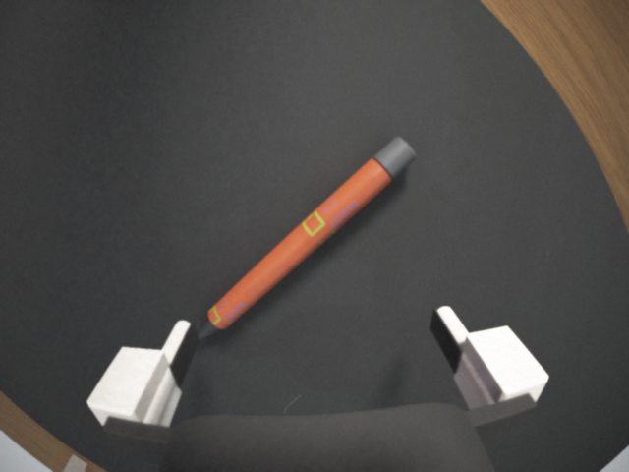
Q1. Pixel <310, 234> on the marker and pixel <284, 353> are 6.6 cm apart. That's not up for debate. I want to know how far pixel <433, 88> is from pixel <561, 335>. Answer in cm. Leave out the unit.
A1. 17

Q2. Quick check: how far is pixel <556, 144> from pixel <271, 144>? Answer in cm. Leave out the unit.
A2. 12.9

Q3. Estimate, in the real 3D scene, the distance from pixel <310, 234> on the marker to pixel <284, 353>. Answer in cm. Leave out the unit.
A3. 6.6

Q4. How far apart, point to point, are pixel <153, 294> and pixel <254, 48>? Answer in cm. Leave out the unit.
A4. 11.4

